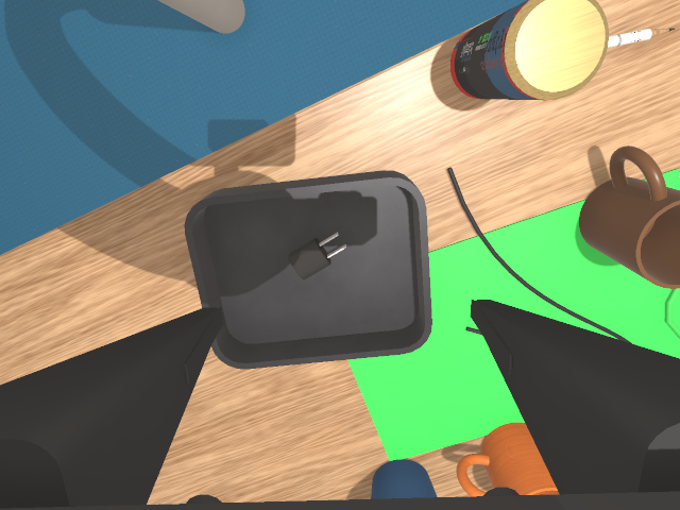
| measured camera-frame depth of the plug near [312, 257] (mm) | 385 |
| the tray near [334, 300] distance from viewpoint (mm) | 419 |
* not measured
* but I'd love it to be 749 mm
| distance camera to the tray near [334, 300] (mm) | 419 |
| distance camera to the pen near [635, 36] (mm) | 344 |
